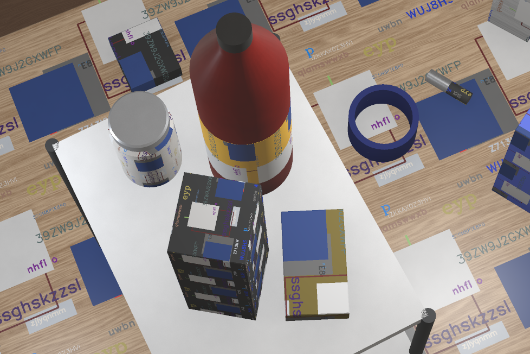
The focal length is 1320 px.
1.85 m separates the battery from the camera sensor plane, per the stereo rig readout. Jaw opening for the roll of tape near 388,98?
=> 0.09 m
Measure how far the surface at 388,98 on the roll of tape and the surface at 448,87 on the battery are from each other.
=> 0.09 m
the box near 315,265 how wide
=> 0.06 m
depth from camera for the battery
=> 1.85 m
